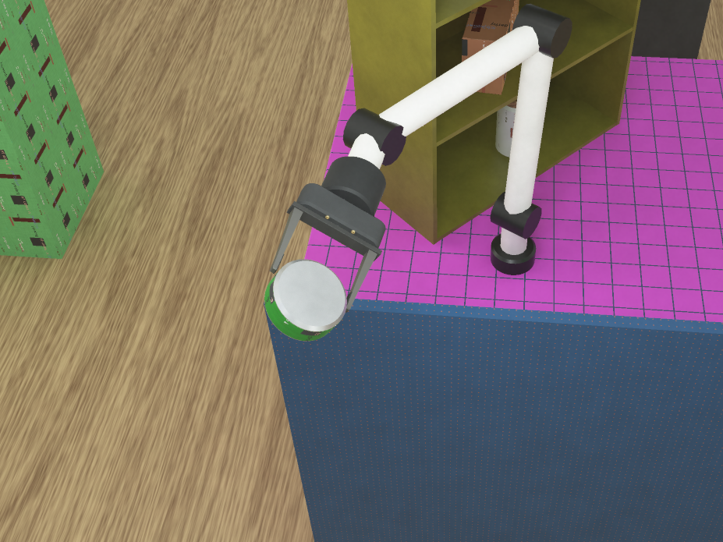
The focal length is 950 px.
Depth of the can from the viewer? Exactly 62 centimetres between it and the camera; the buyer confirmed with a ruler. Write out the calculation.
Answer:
Distance from the camera = 62.0 cm (as stated)
No estimate is needed, so the answer is 62.0 cm.
